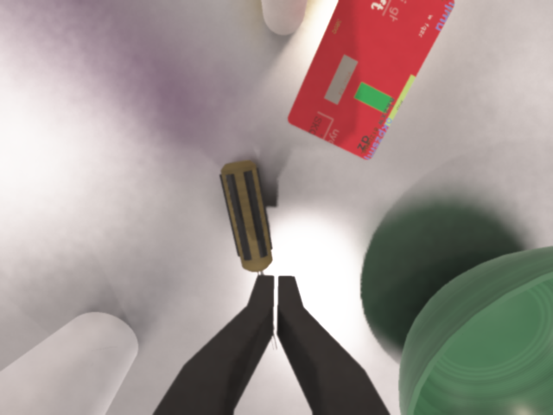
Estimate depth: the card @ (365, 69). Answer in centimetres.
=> 12.5 centimetres.
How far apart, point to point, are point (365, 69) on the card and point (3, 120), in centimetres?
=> 20.3 centimetres.
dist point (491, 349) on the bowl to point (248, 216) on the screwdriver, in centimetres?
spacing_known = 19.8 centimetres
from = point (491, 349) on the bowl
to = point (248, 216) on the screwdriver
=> 19.8 centimetres.
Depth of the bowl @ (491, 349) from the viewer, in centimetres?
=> 16.9 centimetres.
